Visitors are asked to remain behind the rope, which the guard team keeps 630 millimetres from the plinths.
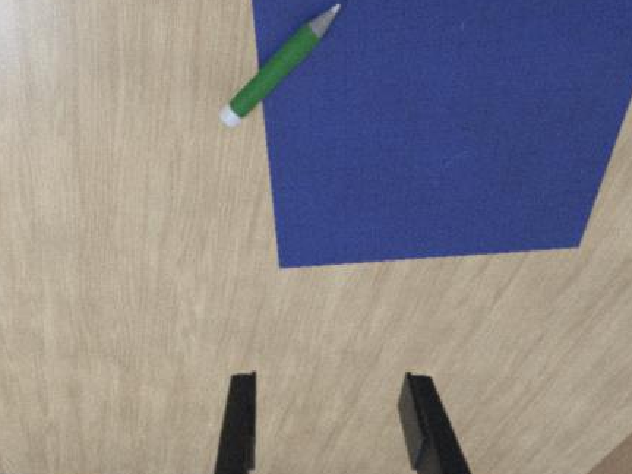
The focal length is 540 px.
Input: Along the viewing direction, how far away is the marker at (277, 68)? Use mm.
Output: 364 millimetres.
